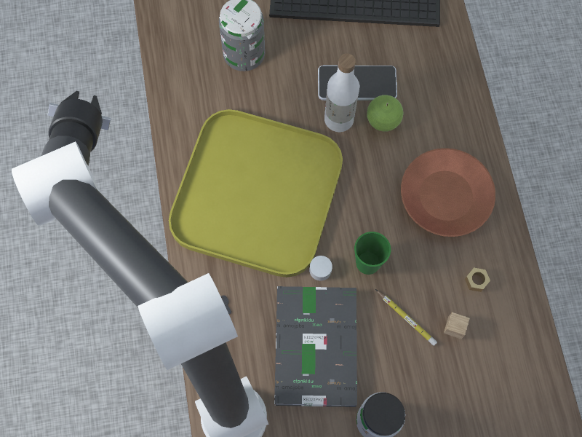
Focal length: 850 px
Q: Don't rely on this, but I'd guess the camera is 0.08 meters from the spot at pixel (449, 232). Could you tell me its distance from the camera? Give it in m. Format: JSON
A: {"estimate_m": 1.63}
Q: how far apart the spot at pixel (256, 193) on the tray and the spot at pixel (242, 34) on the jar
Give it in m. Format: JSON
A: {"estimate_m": 0.3}
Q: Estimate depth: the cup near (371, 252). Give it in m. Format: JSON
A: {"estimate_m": 1.63}
